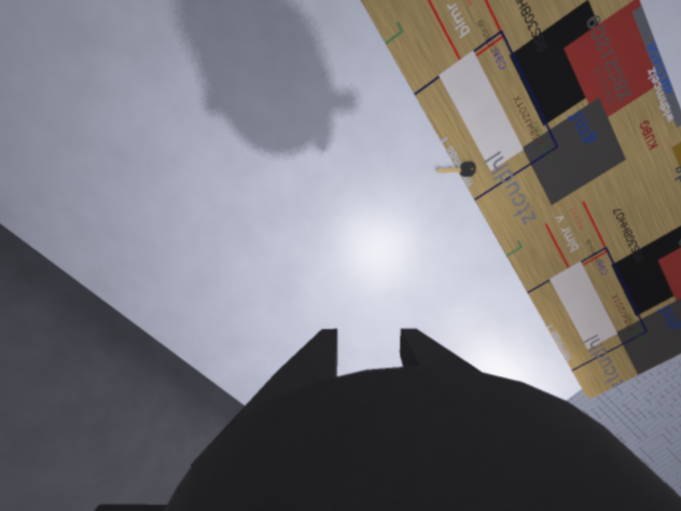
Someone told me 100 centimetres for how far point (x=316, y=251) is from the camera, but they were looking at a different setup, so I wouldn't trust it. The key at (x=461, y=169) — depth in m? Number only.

0.384

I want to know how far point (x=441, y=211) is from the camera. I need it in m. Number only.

0.401

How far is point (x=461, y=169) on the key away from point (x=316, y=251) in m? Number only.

0.215

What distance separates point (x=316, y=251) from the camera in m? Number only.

0.416

